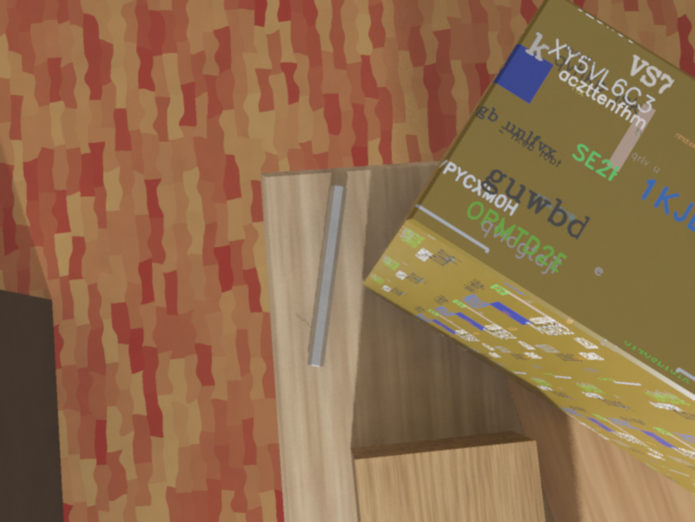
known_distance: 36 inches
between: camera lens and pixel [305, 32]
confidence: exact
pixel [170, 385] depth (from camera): 34.9 inches.
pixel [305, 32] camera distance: 36 inches.
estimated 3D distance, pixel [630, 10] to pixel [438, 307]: 29.7 inches.
